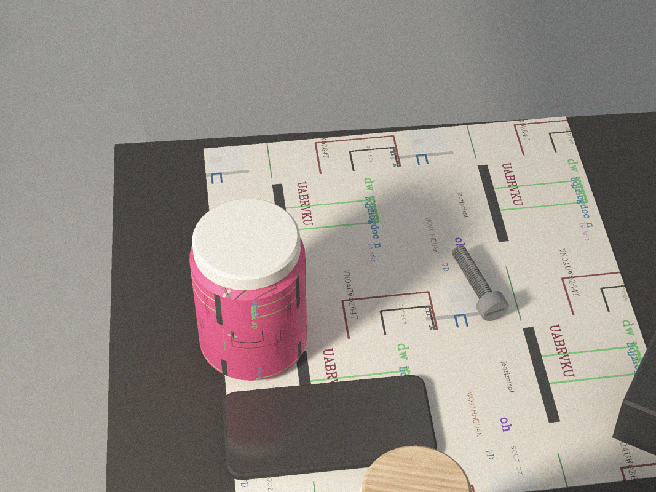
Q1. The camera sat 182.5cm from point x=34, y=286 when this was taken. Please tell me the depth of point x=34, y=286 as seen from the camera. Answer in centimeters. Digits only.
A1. 182.5

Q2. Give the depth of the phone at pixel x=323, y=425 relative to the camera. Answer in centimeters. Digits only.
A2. 80.9

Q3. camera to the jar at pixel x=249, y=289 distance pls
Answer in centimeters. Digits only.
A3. 77

